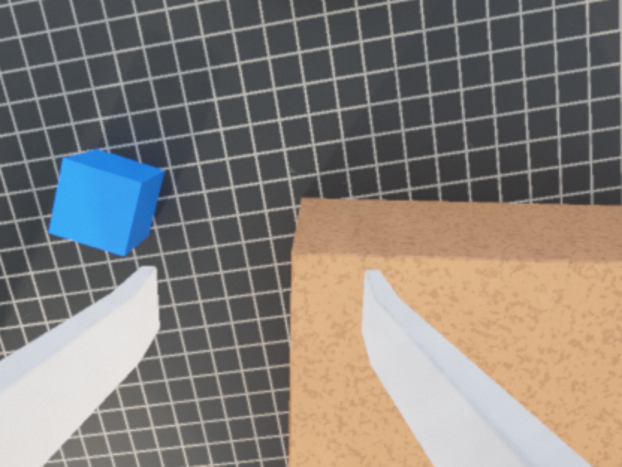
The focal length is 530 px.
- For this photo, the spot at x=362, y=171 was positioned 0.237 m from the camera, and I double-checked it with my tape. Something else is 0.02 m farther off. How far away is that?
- 0.257 m
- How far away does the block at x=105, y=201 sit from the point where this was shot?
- about 0.21 m
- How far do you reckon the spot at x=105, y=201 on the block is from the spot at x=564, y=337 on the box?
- about 0.171 m
